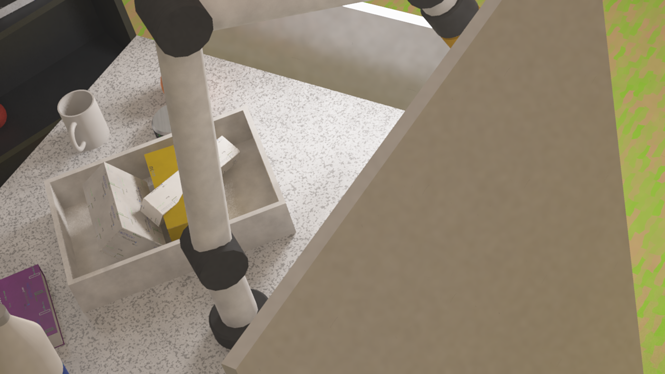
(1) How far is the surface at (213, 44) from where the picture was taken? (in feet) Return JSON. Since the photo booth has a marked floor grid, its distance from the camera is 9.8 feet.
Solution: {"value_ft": 9.8}
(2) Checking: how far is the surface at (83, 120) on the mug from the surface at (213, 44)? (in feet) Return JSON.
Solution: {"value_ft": 1.2}
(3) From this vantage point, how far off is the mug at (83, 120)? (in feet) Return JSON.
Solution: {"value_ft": 8.9}
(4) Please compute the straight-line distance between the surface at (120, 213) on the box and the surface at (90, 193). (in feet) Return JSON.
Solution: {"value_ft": 0.3}
